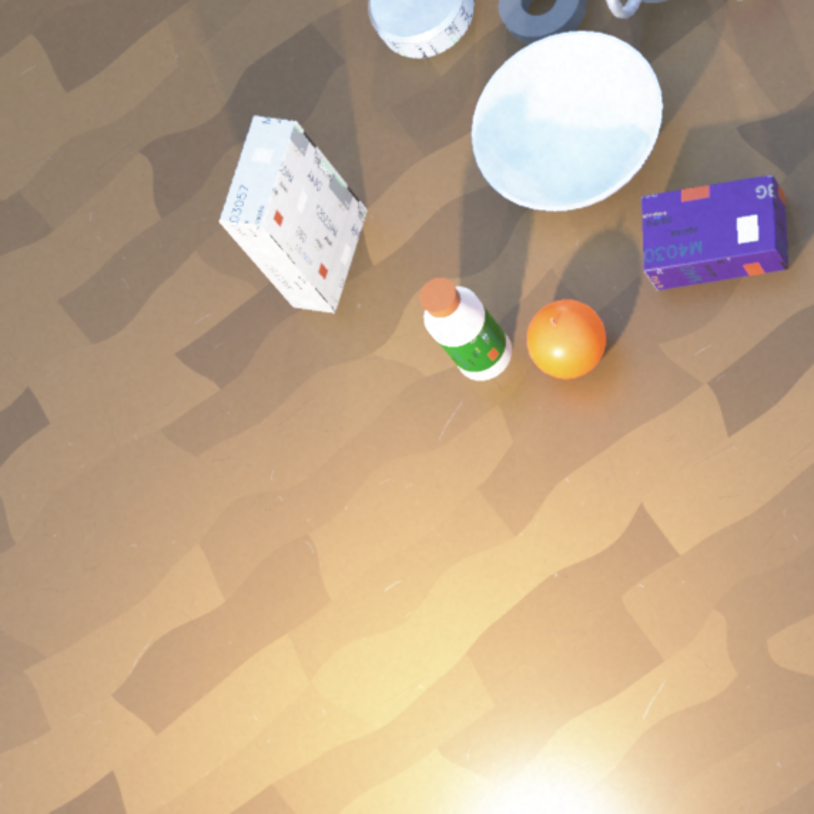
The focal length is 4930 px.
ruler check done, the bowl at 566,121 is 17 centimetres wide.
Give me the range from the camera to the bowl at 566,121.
about 450 centimetres

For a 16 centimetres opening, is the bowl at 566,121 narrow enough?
nope

